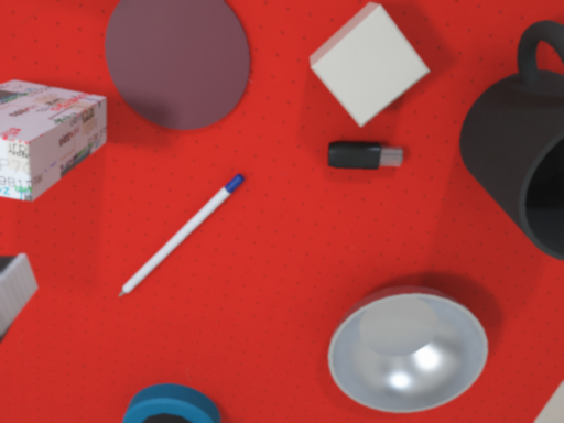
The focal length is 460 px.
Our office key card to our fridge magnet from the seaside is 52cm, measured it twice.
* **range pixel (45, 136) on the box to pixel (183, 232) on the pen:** 13.1cm
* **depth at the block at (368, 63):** 24.8cm
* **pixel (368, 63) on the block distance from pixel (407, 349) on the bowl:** 24.9cm
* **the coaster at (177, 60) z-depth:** 29.1cm
